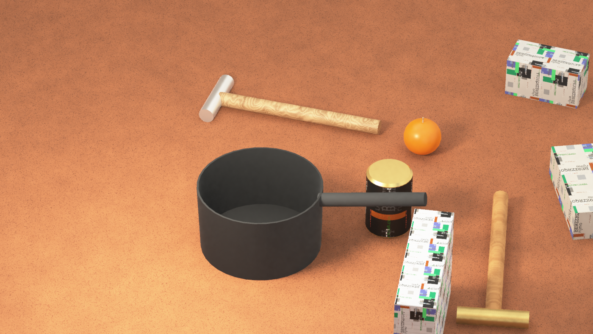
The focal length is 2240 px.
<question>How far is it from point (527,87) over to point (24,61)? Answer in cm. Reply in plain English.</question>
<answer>90 centimetres</answer>
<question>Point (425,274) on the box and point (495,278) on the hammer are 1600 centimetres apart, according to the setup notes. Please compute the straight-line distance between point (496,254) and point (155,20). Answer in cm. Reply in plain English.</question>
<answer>Roughly 92 centimetres.</answer>
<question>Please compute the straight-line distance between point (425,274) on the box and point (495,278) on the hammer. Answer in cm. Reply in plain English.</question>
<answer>About 24 centimetres, going by the photo. Is 1600 centimetres a typo?</answer>
